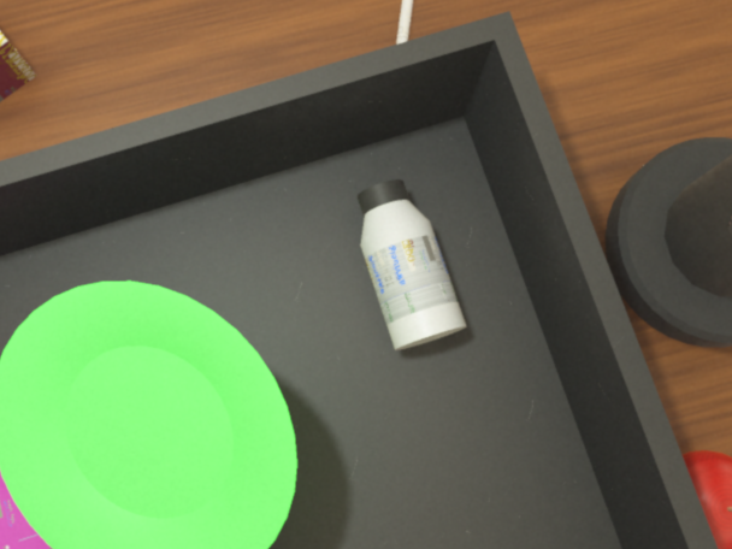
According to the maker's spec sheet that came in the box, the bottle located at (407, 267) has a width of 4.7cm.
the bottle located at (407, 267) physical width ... 4.7cm
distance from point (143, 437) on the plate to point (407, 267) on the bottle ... 19cm
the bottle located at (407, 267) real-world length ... 10.7cm
